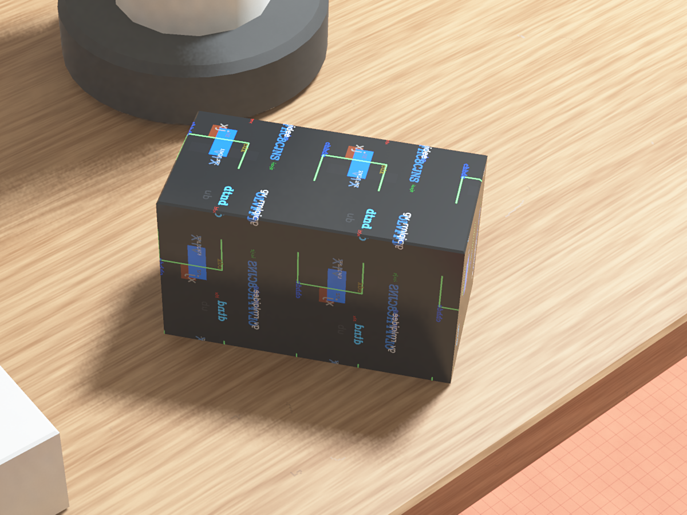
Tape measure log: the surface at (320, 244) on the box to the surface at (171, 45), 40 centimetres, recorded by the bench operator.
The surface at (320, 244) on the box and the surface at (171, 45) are 40 centimetres apart.
